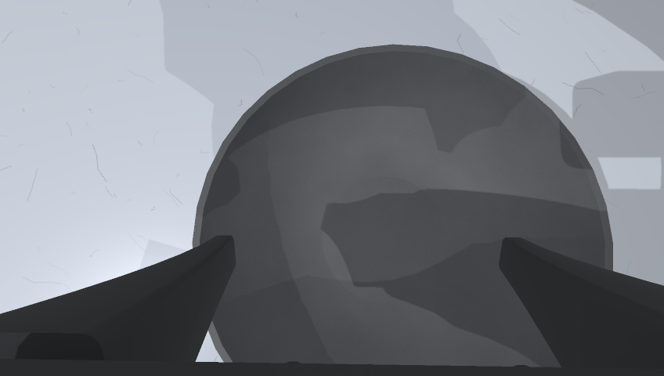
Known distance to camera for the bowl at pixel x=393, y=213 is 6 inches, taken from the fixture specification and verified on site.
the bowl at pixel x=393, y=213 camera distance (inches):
6
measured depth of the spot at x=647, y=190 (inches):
6
